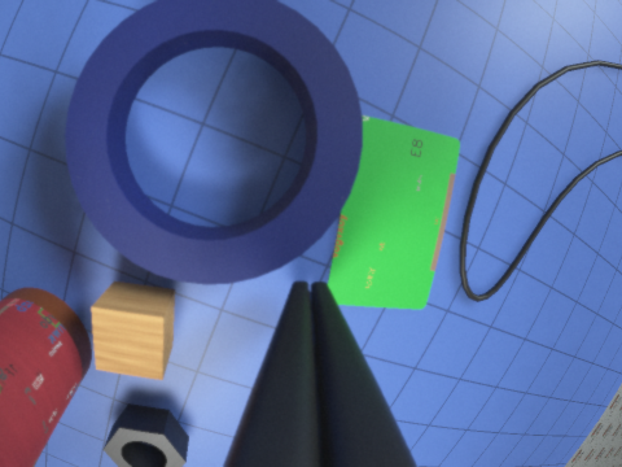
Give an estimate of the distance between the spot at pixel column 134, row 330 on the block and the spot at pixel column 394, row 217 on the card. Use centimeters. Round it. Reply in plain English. They're about 12 cm apart.
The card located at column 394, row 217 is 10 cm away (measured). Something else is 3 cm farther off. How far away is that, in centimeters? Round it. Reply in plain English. That would be 13 cm.
